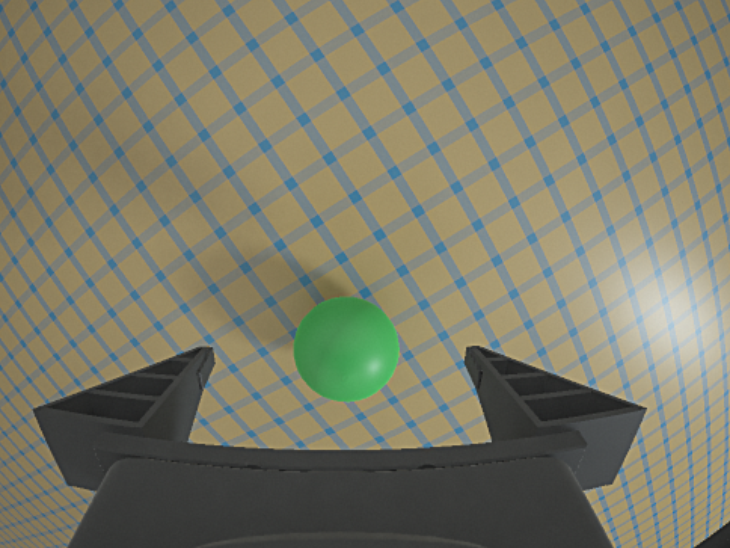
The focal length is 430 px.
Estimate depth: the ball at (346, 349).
15.2cm
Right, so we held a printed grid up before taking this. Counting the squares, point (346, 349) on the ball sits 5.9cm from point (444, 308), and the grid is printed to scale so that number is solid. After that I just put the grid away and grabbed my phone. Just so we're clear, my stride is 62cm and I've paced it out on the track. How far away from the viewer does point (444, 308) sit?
19.2cm
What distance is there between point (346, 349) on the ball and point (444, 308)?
5.9cm
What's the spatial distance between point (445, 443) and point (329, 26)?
20.9cm
